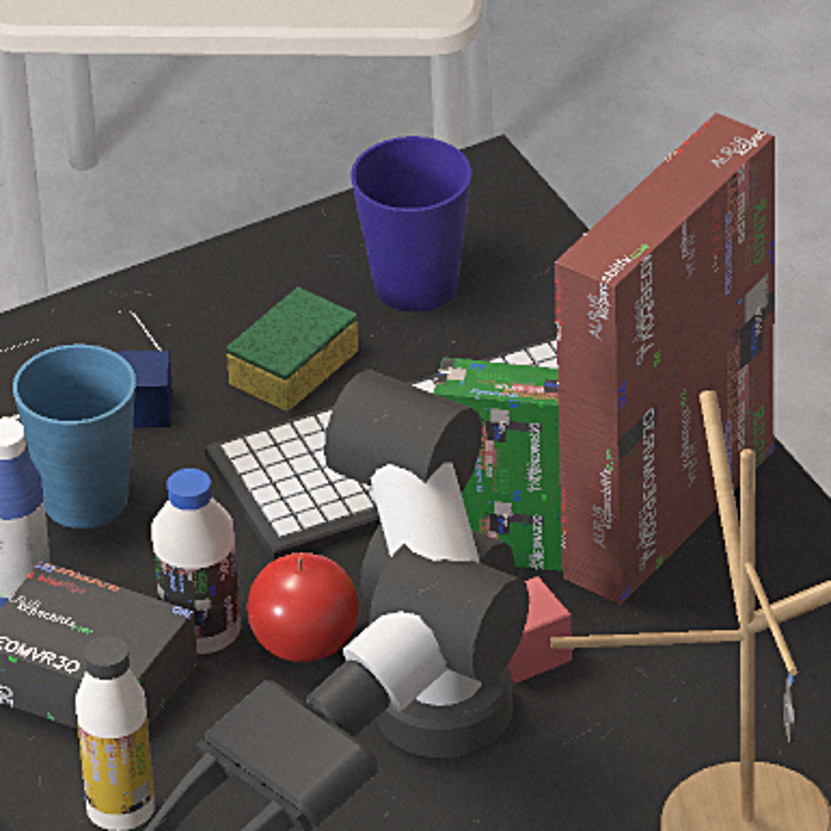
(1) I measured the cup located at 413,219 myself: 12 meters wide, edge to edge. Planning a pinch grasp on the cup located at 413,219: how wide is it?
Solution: Roughly 0.08 meters. The 12 meters figure must have the wrong number or unit.
